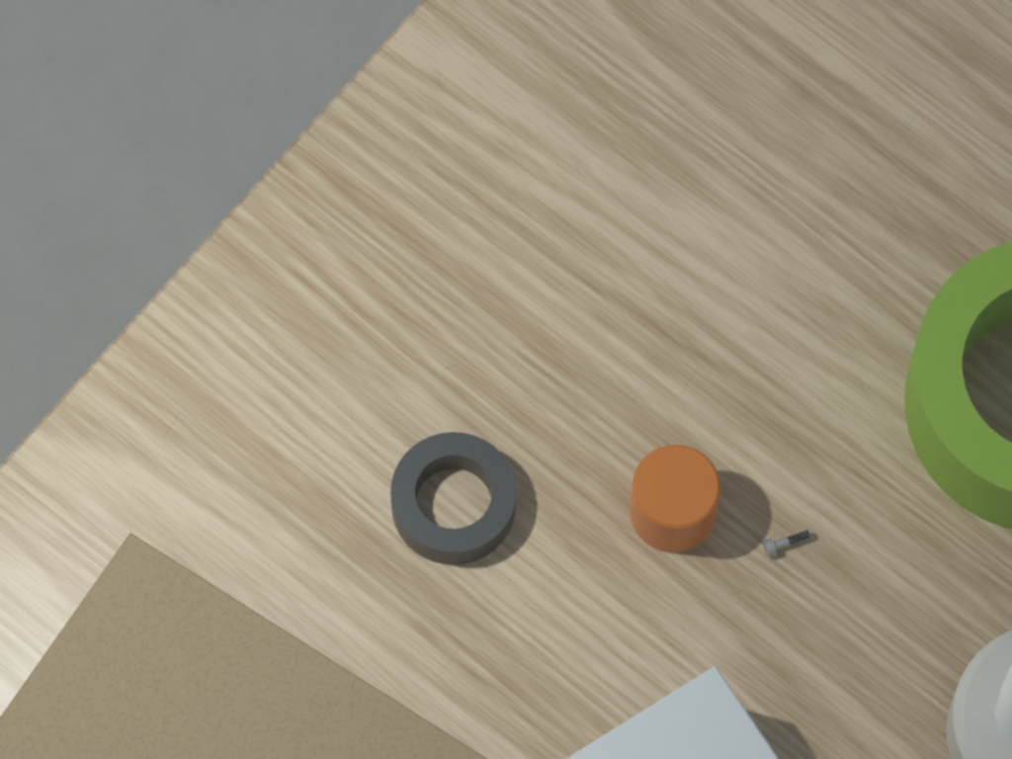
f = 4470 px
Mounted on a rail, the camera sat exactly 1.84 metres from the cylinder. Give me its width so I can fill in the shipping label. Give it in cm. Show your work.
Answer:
Distance: about 184.0 cm (from the question)
Opposite edges: (632, 491), (716, 505)
Apparent size = sqrt((716 - 632)^2 + (505 - 491)^2) = 85 px
Actual size = distance * apparent size / focal length = 184.0 * 85 / 4470 = 3.5 cm
